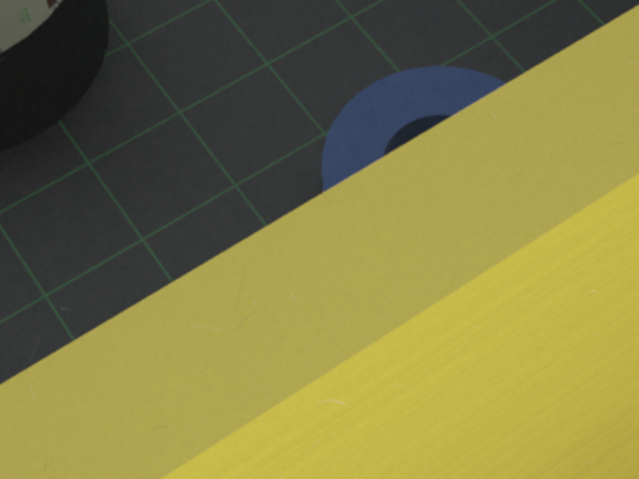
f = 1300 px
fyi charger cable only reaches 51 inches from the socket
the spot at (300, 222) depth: 6 inches
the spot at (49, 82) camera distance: 14 inches
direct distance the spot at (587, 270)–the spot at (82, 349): 3 inches
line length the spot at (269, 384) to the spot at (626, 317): 3 inches
